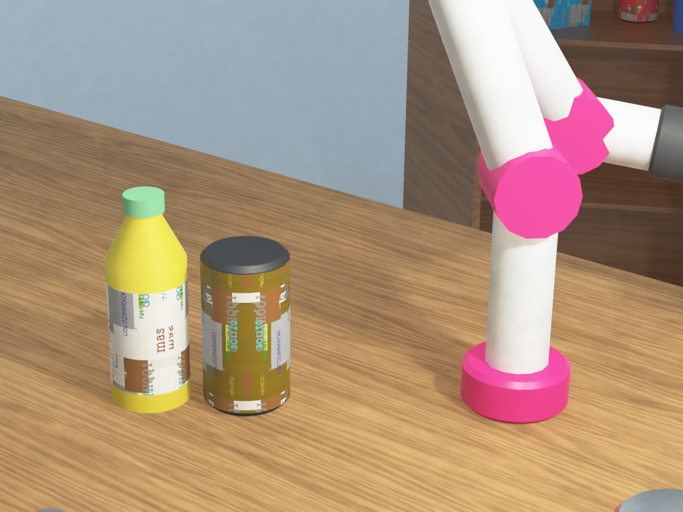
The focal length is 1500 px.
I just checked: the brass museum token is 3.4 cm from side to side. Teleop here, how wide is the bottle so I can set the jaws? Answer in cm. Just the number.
5.9
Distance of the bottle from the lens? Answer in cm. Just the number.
109.2
